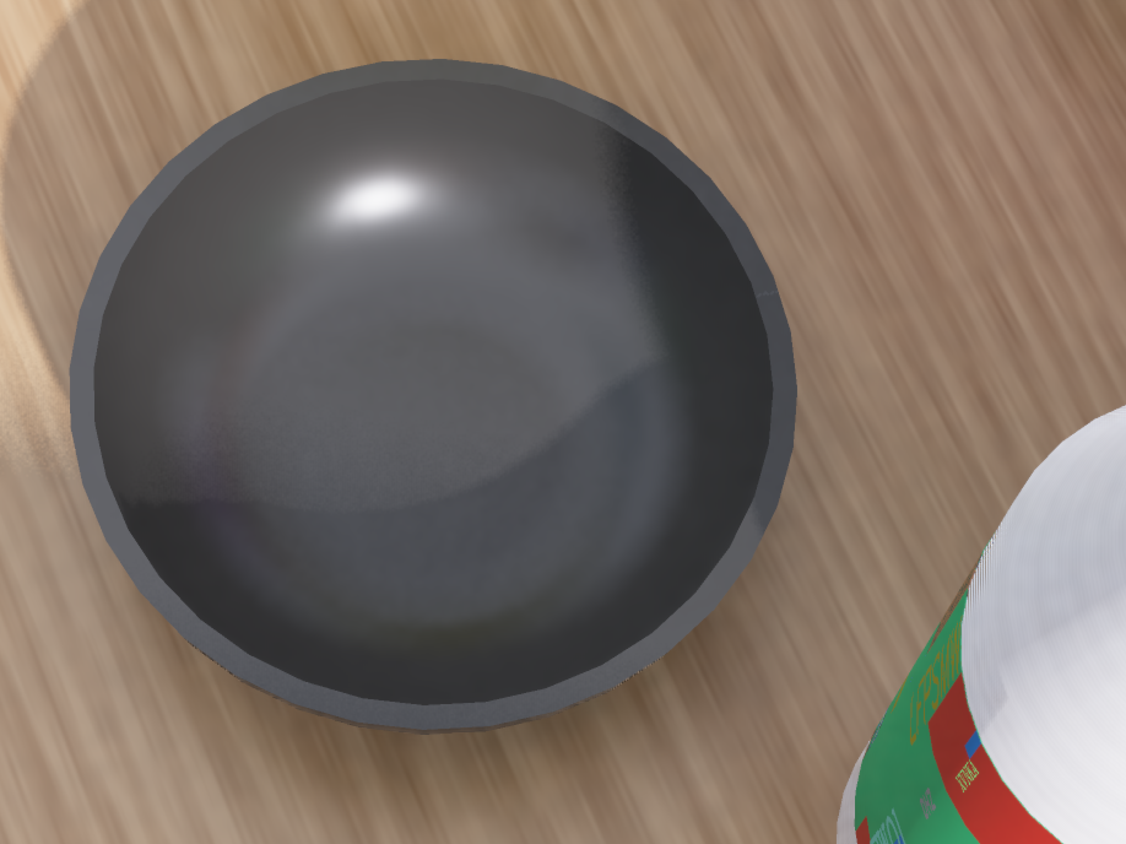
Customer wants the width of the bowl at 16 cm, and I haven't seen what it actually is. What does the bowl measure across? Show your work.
Depth ≈ 33.8 cm
Edge pixels: (177, 630), (687, 157)
Apparent size = sqrt((687 - 177)^2 + (630 - 157)^2) = 696 px
Focal length ≈ 2740 px
True size = depth * apparent size / focal length = 33.8 * 696 / 2740 = 8.6 cm
